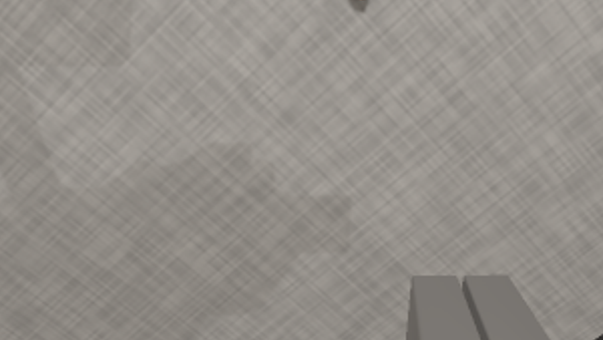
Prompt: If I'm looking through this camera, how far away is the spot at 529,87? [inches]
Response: 12.6 inches.

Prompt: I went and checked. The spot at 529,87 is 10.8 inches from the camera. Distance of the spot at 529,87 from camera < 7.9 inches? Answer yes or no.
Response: No.

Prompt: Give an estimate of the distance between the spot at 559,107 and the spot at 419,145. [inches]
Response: 2.3 inches.

